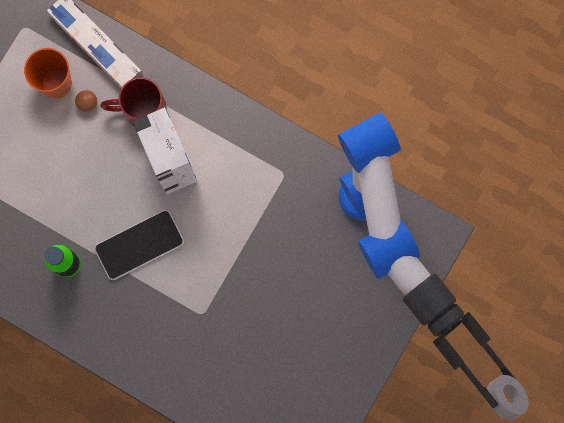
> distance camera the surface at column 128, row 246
2.22m
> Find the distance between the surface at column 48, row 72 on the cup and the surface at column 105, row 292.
0.41m
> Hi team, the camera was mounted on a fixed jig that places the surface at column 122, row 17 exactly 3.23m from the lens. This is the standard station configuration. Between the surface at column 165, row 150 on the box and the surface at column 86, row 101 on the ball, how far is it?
0.26m
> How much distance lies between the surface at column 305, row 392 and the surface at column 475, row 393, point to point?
0.82m
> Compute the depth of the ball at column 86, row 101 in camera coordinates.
2.44m
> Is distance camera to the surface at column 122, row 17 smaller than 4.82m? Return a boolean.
True
